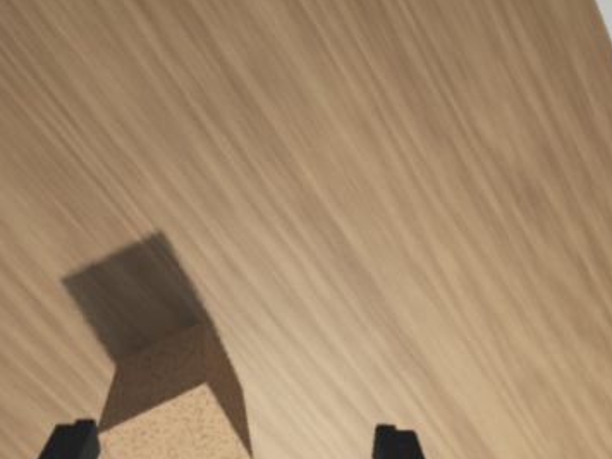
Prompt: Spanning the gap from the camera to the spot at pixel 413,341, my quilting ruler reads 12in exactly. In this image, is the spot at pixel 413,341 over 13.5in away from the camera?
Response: no

